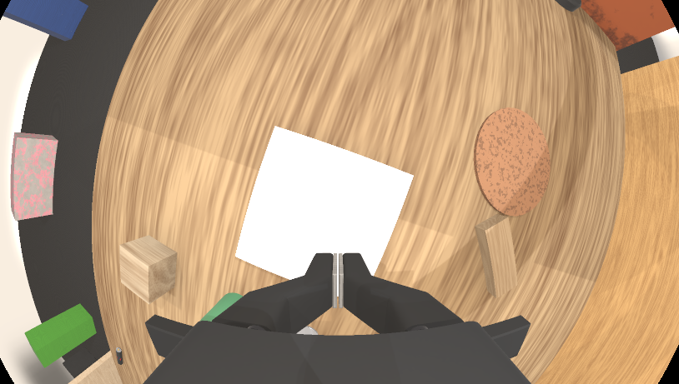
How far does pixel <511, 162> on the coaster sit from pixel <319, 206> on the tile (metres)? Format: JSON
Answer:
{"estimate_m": 0.16}
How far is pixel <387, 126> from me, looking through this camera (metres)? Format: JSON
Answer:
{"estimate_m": 0.161}
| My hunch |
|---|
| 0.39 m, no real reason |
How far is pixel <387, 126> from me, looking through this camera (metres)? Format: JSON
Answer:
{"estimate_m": 0.161}
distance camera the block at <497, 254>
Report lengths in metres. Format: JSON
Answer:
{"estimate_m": 0.15}
